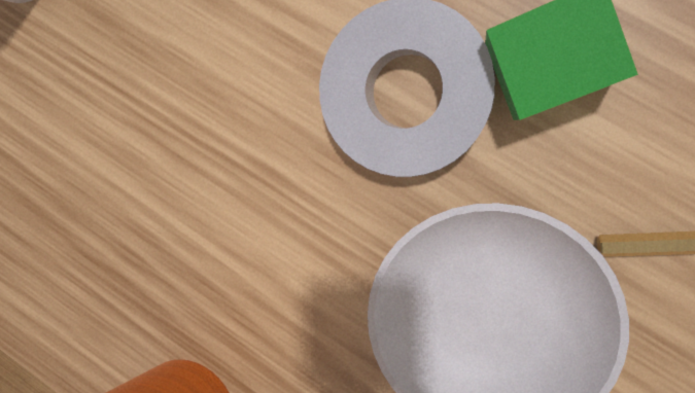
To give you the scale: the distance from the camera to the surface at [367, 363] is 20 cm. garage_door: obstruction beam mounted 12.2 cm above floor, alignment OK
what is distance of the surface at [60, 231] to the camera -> 22.5 cm.
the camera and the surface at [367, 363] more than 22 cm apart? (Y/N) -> N.
